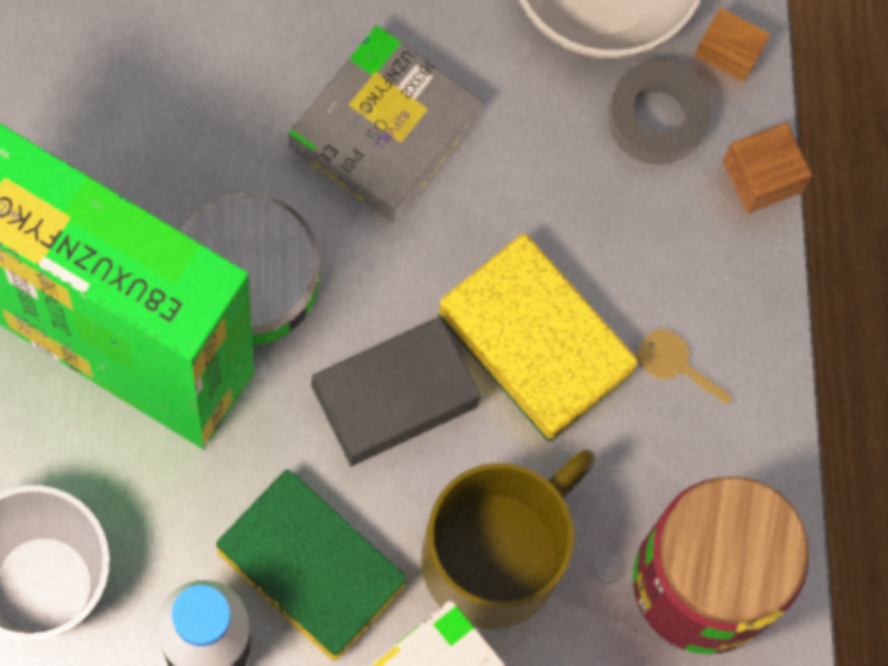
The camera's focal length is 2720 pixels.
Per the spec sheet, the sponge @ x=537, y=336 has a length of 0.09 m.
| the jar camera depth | 1.27 m. |
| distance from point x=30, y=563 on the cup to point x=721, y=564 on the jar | 0.35 m. |
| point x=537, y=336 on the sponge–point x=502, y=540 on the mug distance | 0.1 m. |
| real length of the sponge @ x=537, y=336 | 0.09 m. |
